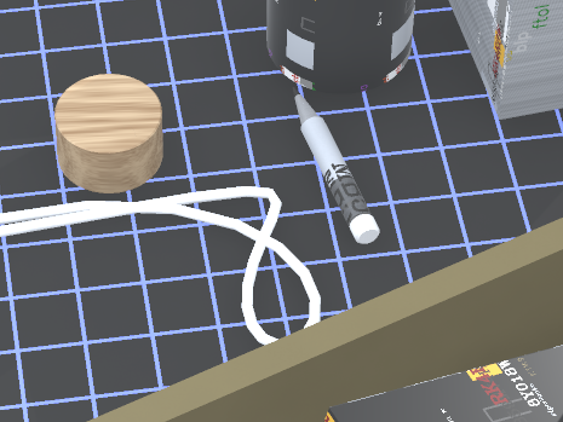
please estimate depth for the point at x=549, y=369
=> Approx. 0.944 m.
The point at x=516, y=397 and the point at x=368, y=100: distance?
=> Approx. 0.235 m.
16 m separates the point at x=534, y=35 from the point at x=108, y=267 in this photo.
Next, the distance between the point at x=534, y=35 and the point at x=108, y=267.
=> I think there's been a mix-up: it looks like 0.195 m, not 16 m.
